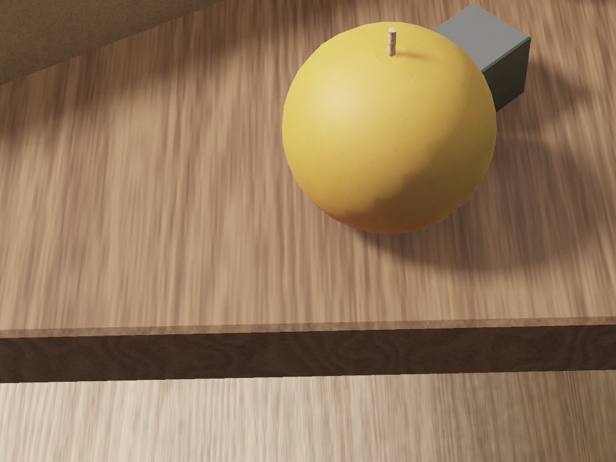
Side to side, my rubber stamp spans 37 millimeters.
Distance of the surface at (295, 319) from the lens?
Looks like 481 millimeters.
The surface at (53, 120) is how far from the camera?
Depth: 546 millimeters.
